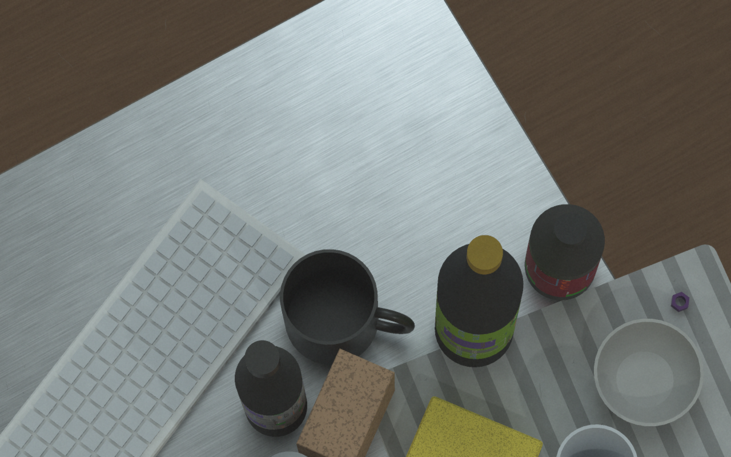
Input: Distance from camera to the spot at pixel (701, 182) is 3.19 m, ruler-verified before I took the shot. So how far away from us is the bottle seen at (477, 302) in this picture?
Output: 2.03 m.
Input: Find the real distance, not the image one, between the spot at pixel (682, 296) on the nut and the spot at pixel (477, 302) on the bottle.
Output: 0.3 m.
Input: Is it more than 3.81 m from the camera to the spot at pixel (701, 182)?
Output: No.
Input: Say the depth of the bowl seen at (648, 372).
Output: 2.23 m.
